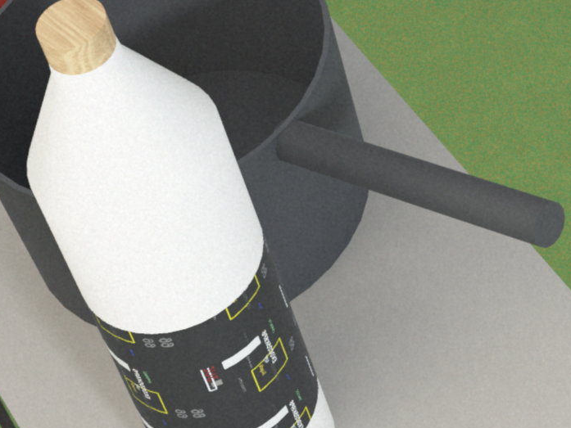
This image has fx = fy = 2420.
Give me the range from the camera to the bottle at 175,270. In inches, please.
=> About 41.5 inches.
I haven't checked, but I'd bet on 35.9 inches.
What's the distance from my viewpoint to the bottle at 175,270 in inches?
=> About 41.5 inches.
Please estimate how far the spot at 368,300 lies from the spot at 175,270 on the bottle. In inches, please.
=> About 9.3 inches.
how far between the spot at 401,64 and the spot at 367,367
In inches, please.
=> About 90 inches.
